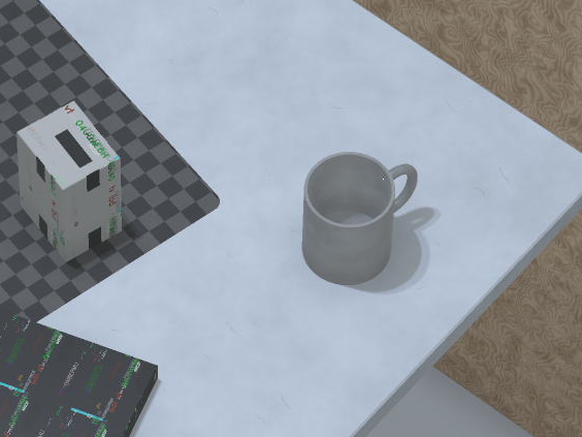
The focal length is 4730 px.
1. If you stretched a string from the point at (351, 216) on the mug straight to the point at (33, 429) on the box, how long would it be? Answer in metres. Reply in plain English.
A straight line from the point at (351, 216) on the mug to the point at (33, 429) on the box would be 0.38 m long.
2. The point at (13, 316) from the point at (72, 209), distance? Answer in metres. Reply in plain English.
In the real scene, the point at (13, 316) and the point at (72, 209) are separated by 0.11 m, point to point.
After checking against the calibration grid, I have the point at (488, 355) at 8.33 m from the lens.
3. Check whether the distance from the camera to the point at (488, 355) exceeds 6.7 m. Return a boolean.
True
